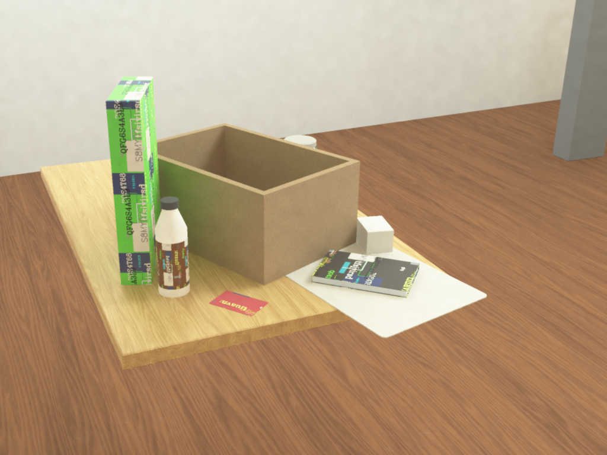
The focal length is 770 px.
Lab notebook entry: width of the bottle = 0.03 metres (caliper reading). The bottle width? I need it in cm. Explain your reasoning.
Actual span = 3.0 cm (as stated)
So the width is 3.0 cm.
